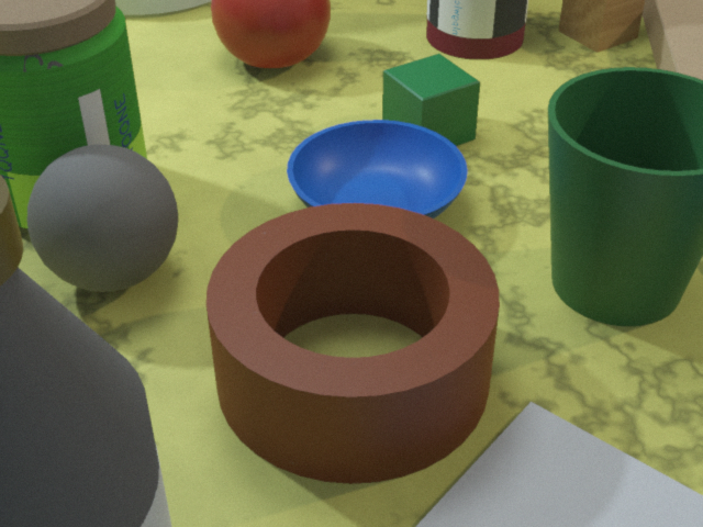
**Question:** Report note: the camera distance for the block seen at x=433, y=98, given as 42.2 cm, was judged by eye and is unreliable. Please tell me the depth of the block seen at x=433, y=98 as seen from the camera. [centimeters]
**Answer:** 52.9 cm.

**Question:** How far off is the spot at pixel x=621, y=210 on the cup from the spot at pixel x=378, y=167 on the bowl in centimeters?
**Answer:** 16.8 cm.

